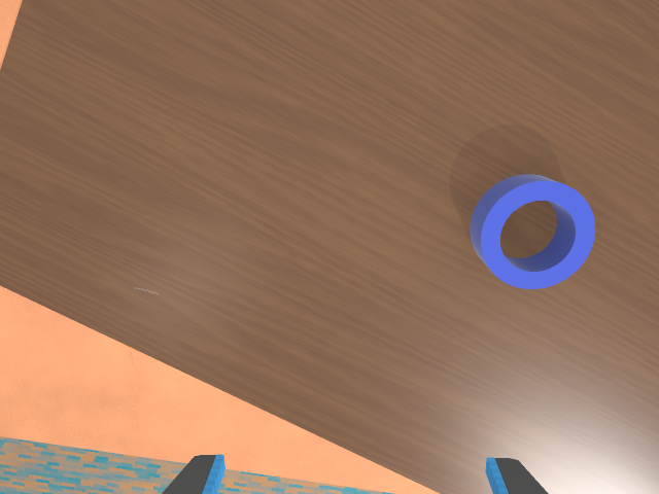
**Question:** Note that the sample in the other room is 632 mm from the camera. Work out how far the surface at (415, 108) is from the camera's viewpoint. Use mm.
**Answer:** About 215 mm

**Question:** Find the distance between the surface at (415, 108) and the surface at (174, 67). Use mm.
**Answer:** About 107 mm

